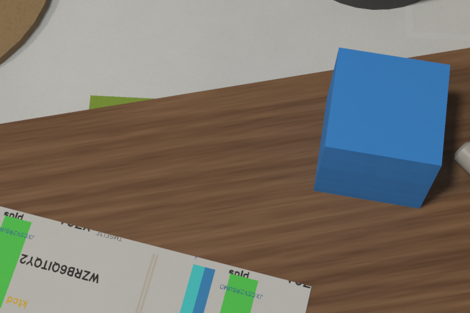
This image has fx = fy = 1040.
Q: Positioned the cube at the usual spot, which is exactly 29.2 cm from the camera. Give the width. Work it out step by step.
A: Depth = 29.2 cm (as stated)
Edge pixels: (323, 119), (443, 138)
Size in pixels = sqrt((443 - 323)**2 + (138 - 119)**2) = 121 px
Physical size = depth * size in pixels / focal length = 29.2 * 121 / 1040 = 3.4 cm
